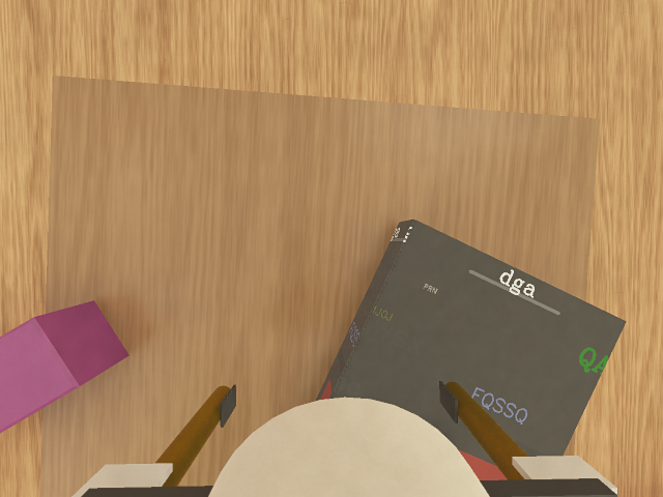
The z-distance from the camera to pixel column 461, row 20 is 8 in.
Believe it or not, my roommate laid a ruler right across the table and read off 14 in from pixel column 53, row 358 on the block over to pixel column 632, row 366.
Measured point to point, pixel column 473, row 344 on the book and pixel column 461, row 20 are 8 in apart.
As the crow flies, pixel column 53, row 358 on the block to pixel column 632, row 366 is 14 in.
